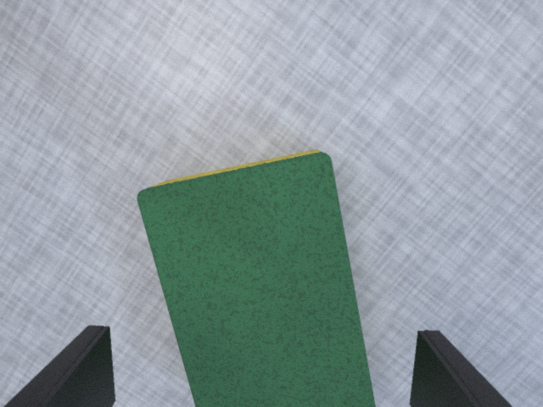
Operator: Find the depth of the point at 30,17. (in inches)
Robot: 5.6 inches
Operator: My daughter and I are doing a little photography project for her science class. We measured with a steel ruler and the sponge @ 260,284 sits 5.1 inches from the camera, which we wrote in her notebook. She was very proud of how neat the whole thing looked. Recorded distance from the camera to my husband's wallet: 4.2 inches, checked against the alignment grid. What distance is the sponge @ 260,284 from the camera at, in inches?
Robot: 5.1 inches
